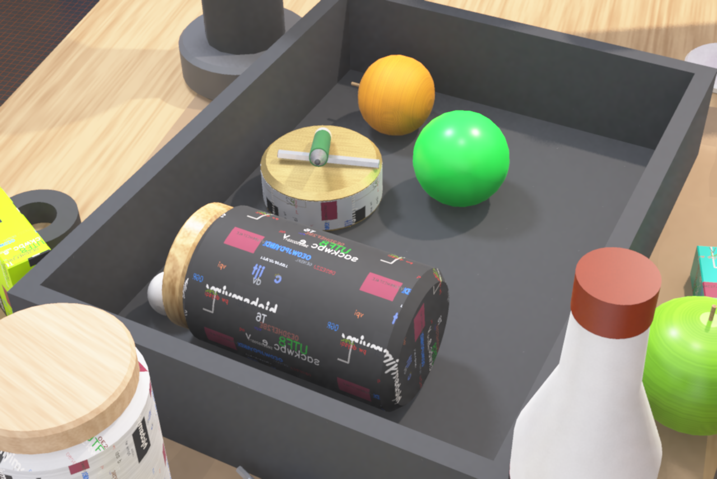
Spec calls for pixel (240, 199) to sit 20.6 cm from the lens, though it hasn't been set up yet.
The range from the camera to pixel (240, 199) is 79 cm.
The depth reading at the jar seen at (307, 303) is 60.2 cm.
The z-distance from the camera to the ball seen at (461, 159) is 73.3 cm.
